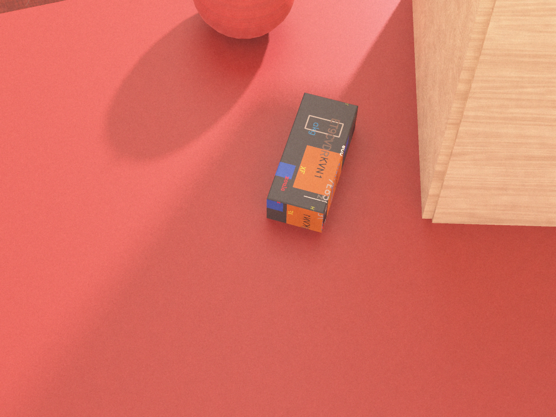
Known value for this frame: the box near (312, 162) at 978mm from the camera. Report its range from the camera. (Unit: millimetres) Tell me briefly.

That's 978mm.

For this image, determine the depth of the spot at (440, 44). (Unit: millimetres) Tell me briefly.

The camera is 906mm from the spot at (440, 44).

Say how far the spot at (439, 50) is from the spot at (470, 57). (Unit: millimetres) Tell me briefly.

Straight line: 137mm.

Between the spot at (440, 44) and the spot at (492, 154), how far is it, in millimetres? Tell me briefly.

Straight line: 107mm.

